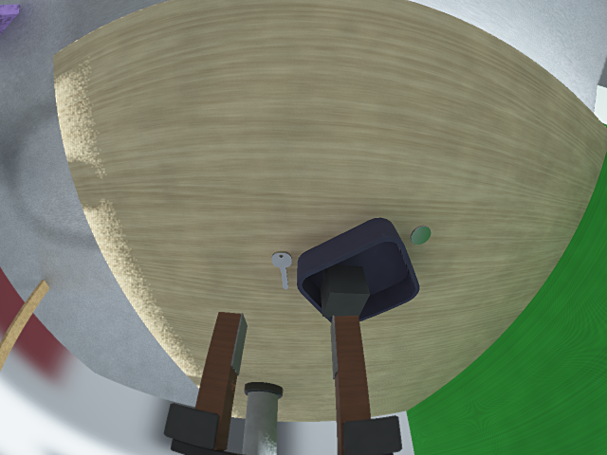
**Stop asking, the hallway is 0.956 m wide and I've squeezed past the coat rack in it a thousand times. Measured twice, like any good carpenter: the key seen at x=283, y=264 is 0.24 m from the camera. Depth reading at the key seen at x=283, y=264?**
0.24 m.

